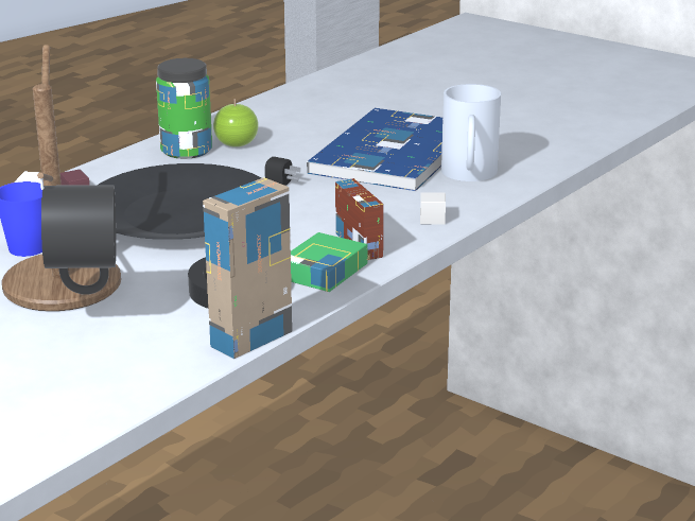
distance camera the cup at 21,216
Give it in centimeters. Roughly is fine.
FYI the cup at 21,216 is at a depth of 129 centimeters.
129 centimeters

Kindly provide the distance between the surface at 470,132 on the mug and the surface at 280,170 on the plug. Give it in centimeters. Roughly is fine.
19 centimeters

